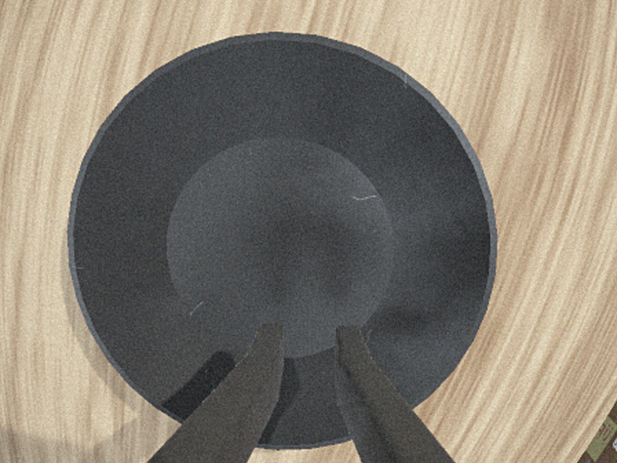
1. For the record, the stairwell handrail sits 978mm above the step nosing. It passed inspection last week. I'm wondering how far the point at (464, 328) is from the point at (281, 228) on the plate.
84mm
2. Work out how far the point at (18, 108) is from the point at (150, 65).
72mm
